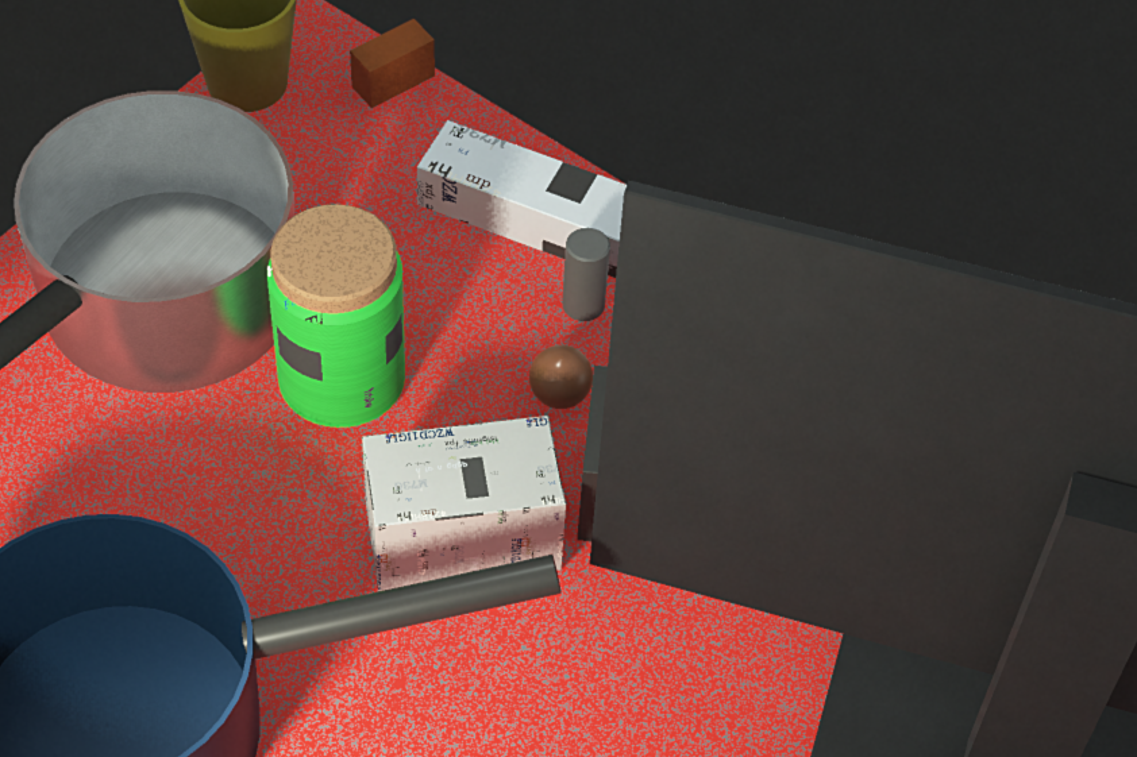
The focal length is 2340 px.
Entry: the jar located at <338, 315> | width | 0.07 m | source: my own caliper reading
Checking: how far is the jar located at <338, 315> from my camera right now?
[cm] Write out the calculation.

Physical size ≈ 7.0 cm (your figure)
Endpoints: (272, 318), (403, 313)
Size in pixels = sqrt((403 - 272)^2 + (318 - 313)^2) = 131 px
Distance = focal length * physical size / size in pixels = 2340 * 7.0 / 131 = 125.0 cm
